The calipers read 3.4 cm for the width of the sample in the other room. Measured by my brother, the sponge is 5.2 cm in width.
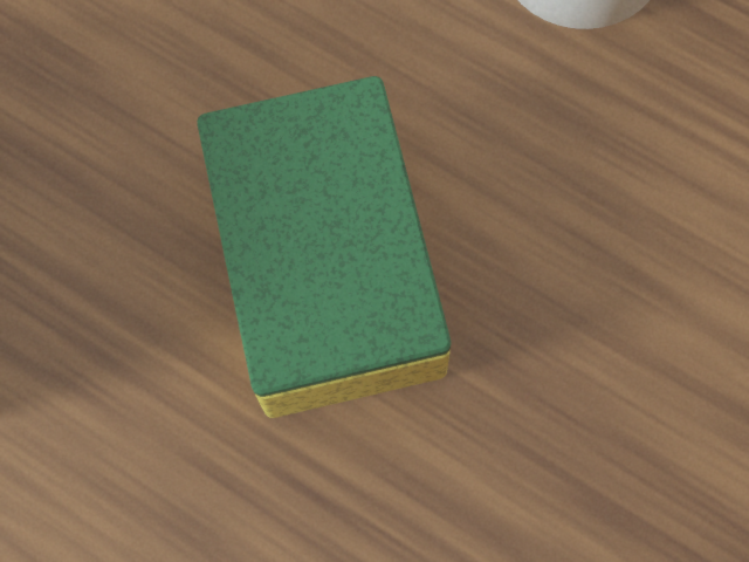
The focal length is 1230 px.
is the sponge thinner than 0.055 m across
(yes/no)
Yes.
